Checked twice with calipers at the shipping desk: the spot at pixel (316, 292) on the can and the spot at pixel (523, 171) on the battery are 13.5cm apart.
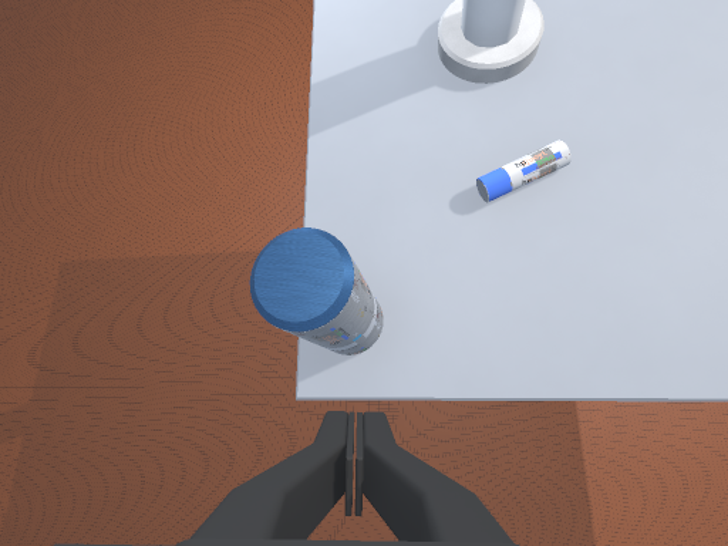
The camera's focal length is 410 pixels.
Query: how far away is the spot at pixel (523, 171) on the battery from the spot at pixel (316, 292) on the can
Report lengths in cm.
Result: 13.5 cm.
